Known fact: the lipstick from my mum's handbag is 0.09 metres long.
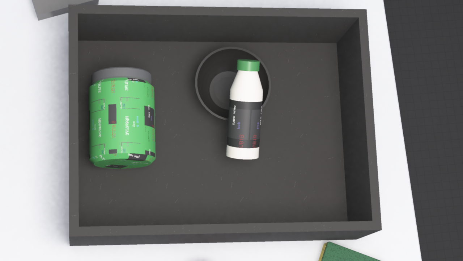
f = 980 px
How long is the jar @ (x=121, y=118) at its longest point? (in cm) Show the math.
Depth: about 130.5 cm
Endpoints: (121, 67), (122, 168)
Apparent size = sqrt((122 - 121)^2 + (168 - 67)^2) = 101 px
Actual size = depth * apparent size / focal length = 130.5 * 101 / 980 = 13.4 cm
